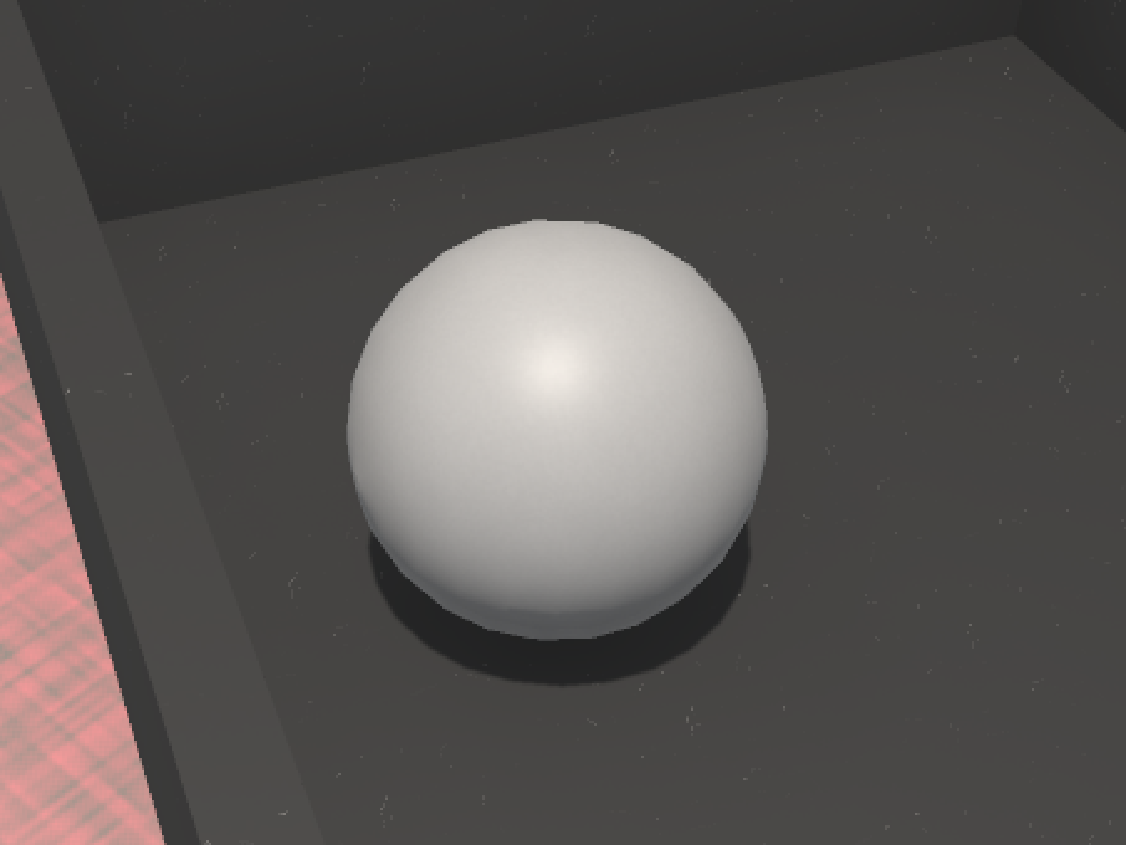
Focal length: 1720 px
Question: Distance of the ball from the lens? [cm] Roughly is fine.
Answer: About 24 cm.

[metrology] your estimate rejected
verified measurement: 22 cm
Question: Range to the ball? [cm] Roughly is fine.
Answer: 22 cm.

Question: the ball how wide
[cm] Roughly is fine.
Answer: About 6 cm.

